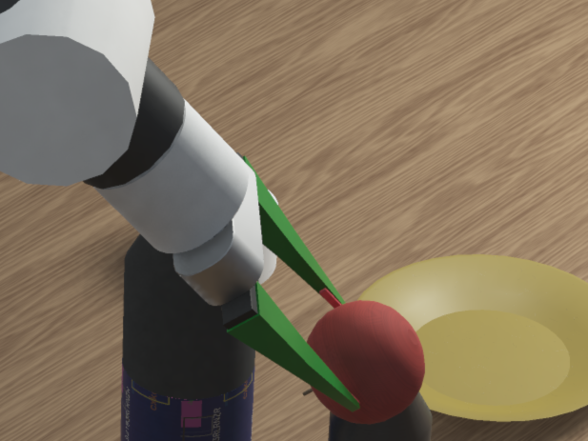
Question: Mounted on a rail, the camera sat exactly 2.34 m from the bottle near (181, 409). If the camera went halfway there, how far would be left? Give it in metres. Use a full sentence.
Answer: That comes to 1.17 m.

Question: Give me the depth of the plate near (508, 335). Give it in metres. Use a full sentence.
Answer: The camera is separated from the plate near (508, 335) by 2.66 m.

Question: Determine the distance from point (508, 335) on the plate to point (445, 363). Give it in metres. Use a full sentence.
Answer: A straight line from point (508, 335) on the plate to point (445, 363) would be 0.06 m long.

